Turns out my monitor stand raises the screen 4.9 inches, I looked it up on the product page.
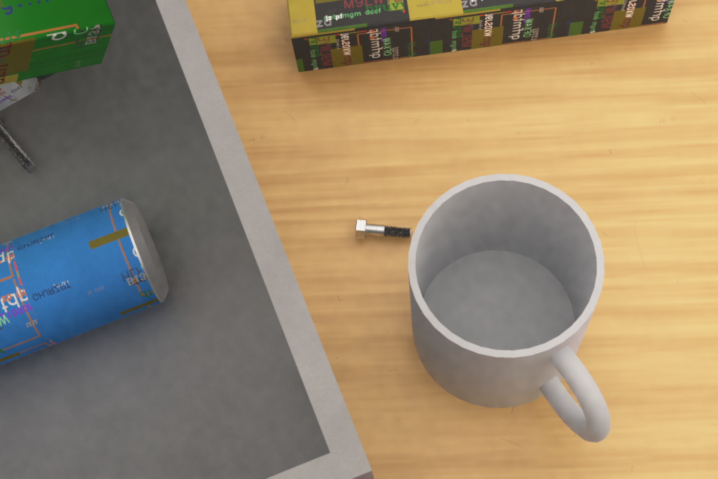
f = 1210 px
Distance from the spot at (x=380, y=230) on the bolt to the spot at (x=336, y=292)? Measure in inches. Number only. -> 1.5
